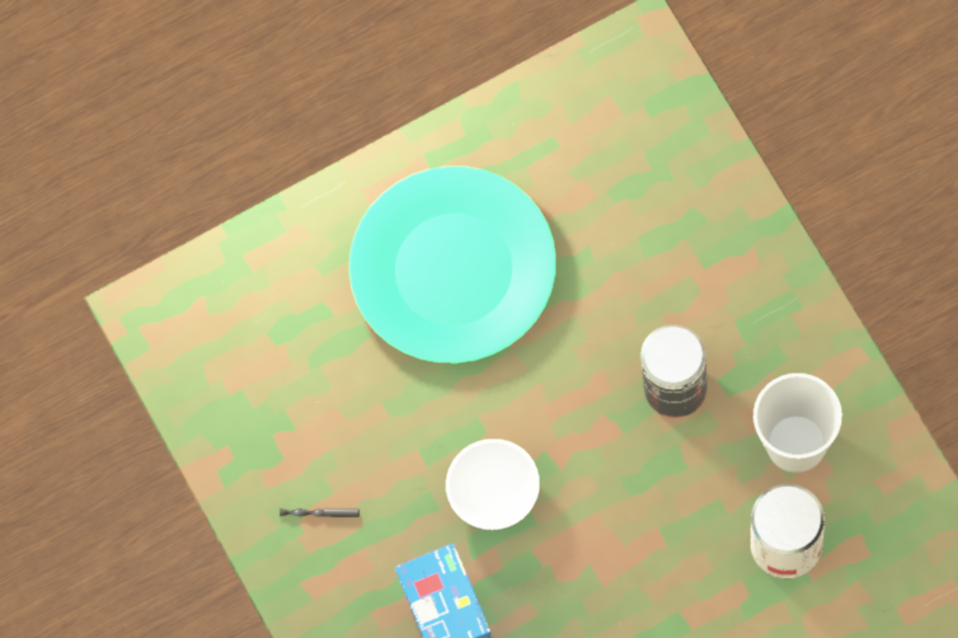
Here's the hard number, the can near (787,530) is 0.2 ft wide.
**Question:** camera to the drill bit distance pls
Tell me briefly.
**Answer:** 10.7 ft from the camera.

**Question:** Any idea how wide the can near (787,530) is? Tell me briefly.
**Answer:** The stated value is 0.2 ft.

